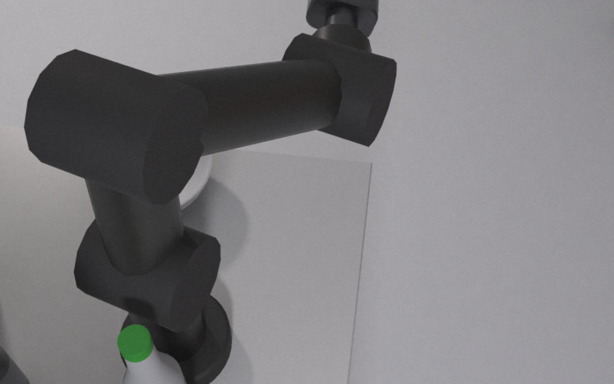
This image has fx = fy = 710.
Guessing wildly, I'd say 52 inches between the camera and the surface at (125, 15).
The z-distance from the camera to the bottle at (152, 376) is 27 inches.
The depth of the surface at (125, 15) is 91 inches.
